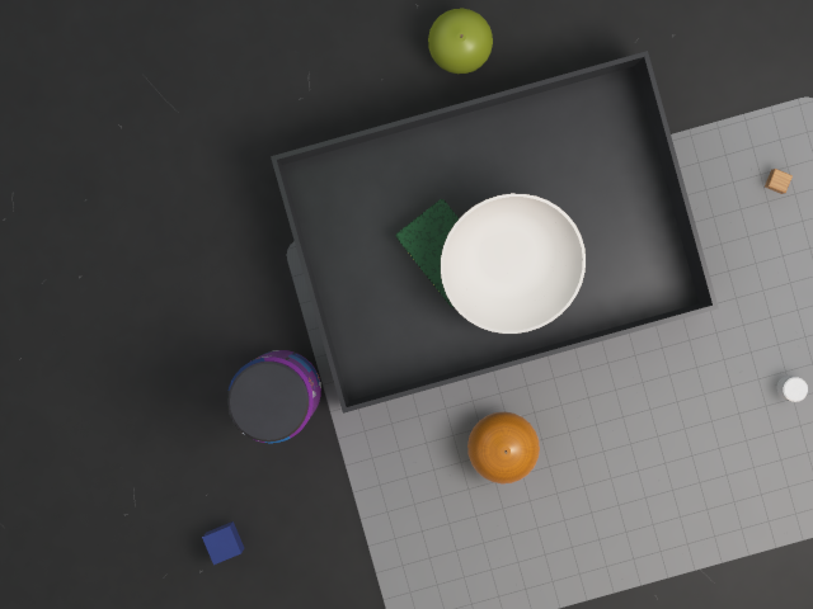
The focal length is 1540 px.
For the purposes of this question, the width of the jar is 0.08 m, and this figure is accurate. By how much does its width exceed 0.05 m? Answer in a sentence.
Going by the figure you gave, it's 0.03 m.
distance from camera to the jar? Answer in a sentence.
Measured from the camera, the jar is 1.47 m away.
